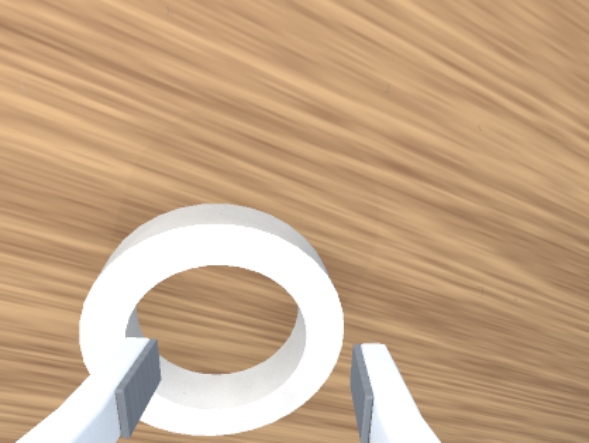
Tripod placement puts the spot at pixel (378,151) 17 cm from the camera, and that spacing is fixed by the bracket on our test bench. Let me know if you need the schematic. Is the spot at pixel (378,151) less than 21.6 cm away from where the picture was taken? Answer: yes
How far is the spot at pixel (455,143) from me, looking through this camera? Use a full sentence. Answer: The camera sees the spot at pixel (455,143) at a depth of 17.4 cm.
